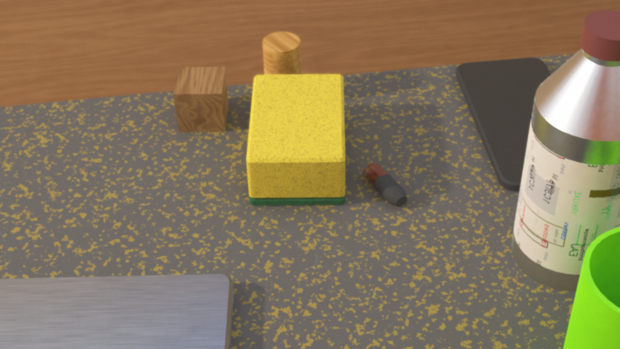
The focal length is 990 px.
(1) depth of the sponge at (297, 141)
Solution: Approximately 65.7 cm
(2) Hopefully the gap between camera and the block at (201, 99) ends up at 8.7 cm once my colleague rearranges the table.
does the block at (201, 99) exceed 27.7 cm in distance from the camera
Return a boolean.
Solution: True
